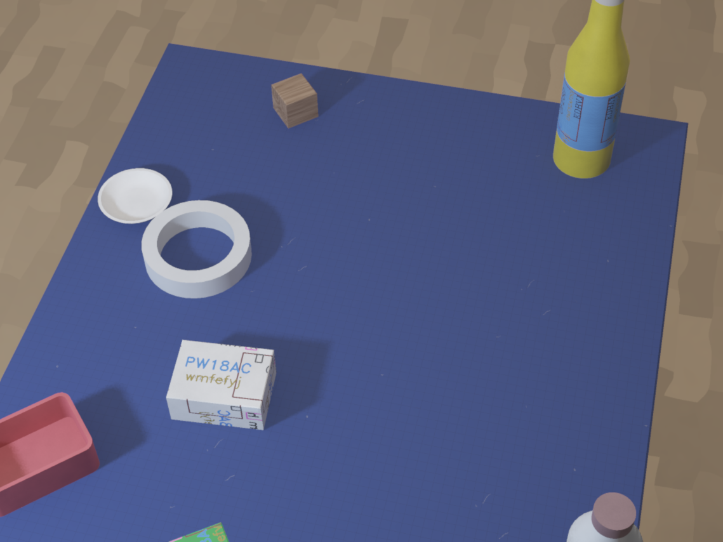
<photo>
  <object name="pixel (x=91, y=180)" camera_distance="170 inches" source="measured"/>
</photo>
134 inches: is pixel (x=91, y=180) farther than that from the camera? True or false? True.
